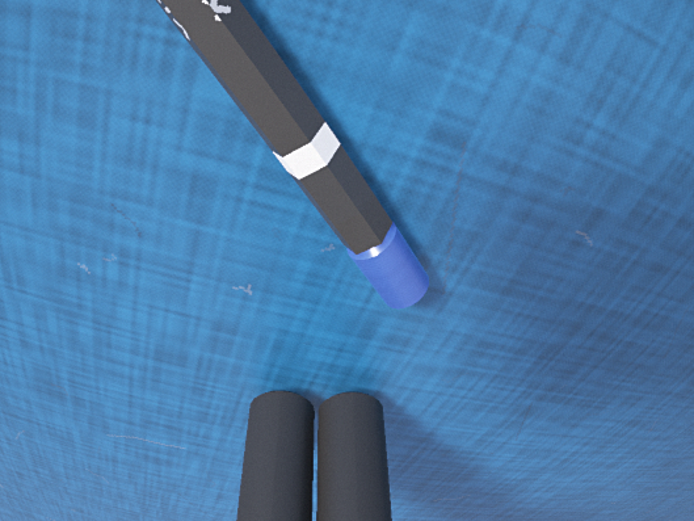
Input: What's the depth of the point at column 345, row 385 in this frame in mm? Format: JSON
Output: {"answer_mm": 102}
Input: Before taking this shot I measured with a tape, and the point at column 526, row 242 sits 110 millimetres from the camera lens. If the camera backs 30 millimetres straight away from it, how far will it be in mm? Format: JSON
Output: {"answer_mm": 140}
